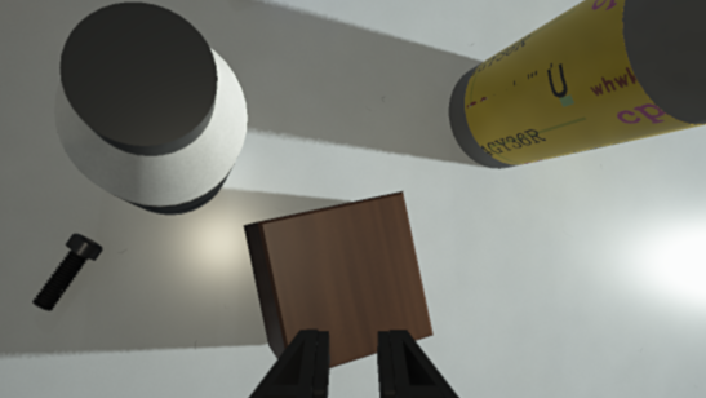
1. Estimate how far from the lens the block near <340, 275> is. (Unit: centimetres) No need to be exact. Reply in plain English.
16 centimeters or so.
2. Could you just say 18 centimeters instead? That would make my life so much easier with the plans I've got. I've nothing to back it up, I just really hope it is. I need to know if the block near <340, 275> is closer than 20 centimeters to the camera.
Yes
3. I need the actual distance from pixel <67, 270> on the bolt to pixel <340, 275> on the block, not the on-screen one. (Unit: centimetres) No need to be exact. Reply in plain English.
Roughly 10 centimeters.
